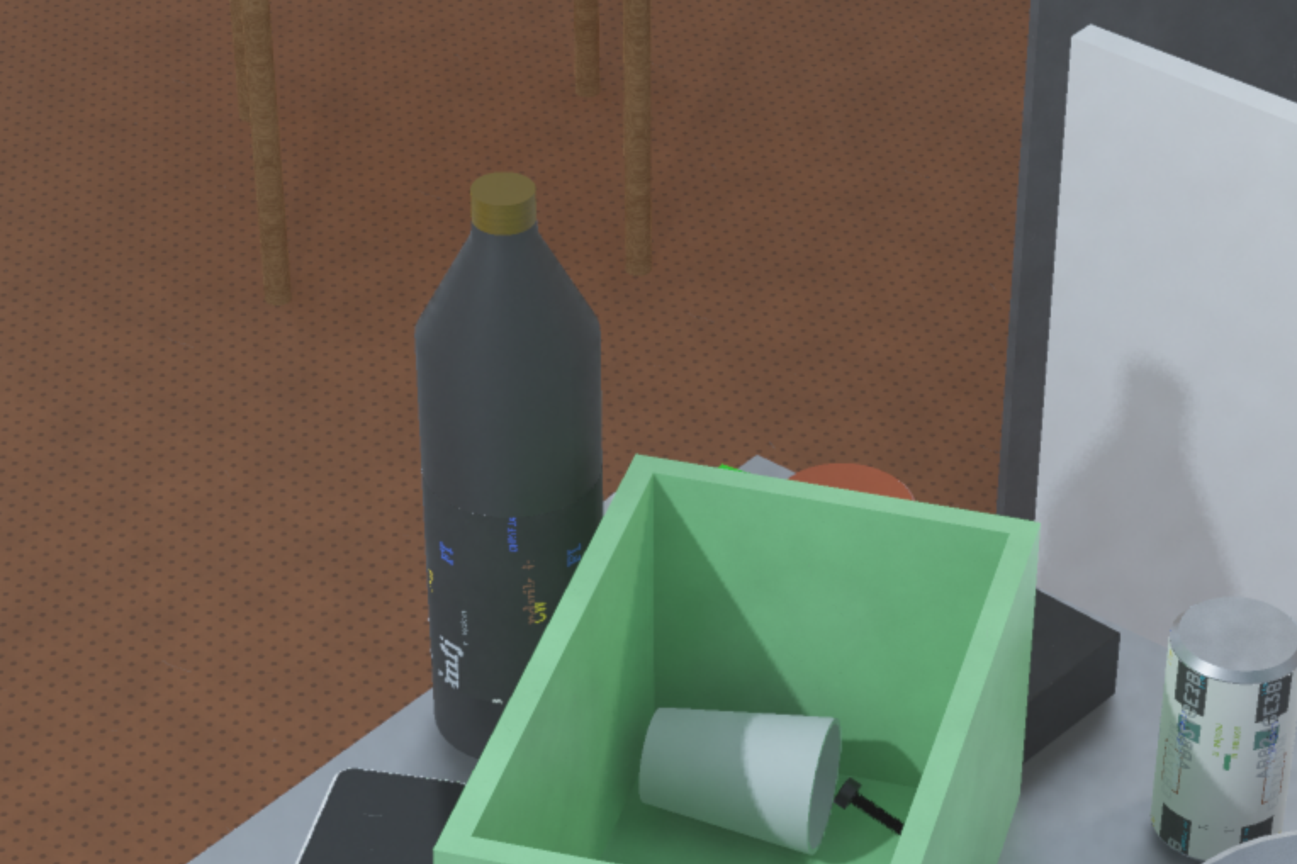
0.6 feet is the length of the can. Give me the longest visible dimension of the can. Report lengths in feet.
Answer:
0.6 feet.
